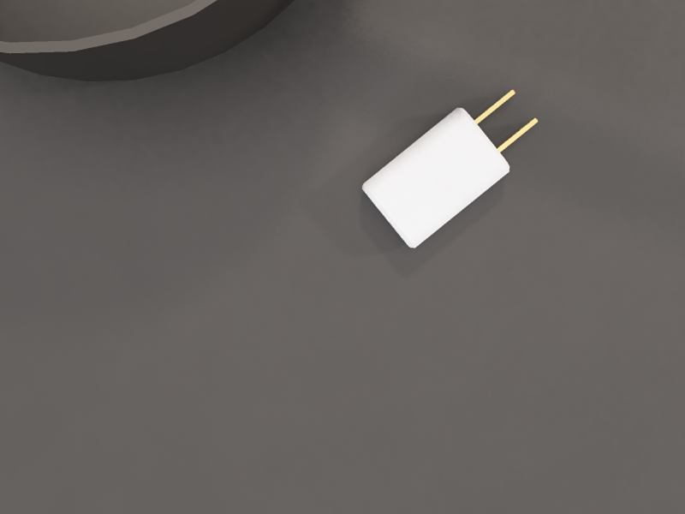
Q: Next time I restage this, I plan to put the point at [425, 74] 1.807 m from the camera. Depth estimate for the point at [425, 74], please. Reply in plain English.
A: The distance from the camera to the point at [425, 74] is 0.502 m.
